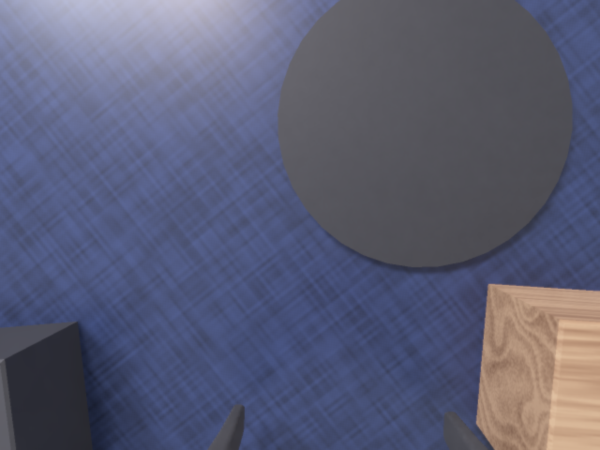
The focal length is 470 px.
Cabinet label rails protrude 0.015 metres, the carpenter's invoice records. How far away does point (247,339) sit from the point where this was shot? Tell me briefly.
Point (247,339) sits about 0.16 metres away.
